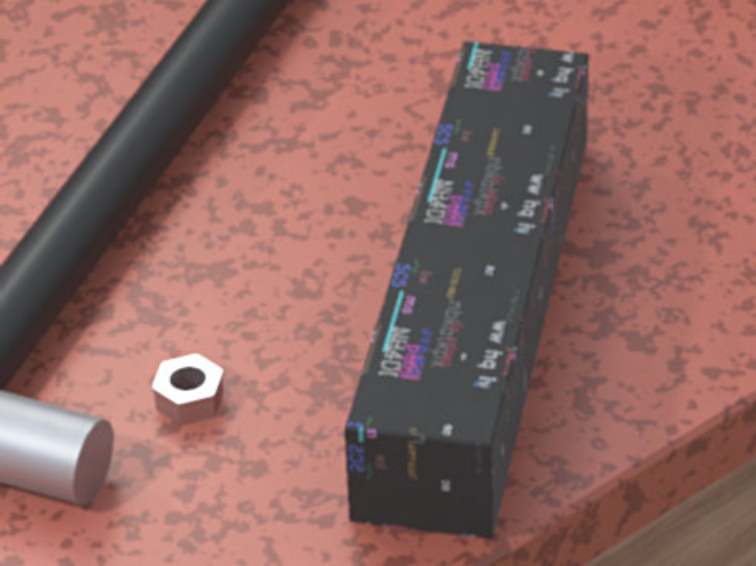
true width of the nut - 0.8 inches
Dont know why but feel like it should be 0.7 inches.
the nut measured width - 0.8 inches
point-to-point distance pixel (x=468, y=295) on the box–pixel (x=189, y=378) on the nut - 3.8 inches
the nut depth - 35.1 inches
